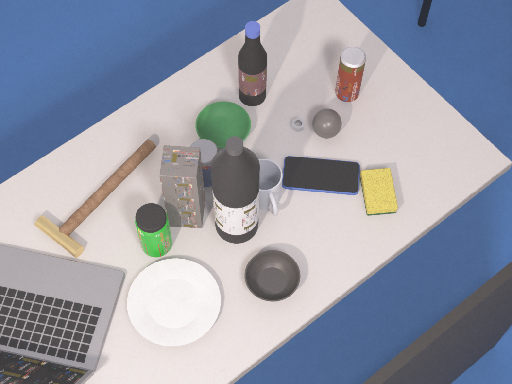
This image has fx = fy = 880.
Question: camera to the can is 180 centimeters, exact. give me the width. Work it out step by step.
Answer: Depth ≈ 180.0 cm (as stated)
Edges: (338, 72), (362, 76)
Span in the image = √((362 - 338)² + (76 - 72)²) = 24 px
True span = depth × span in the image / focal length = 180.0 × 24 / 880 = 4.9 cm
